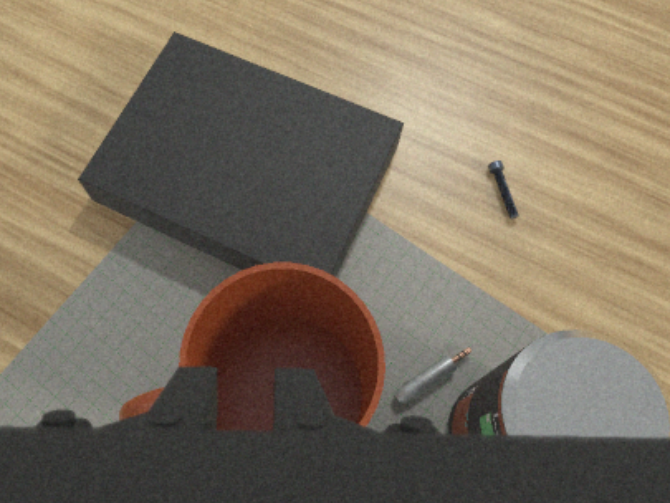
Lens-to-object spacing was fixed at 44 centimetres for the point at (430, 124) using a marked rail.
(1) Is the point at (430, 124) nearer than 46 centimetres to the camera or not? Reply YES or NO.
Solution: YES
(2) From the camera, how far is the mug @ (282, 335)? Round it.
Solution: 39 centimetres
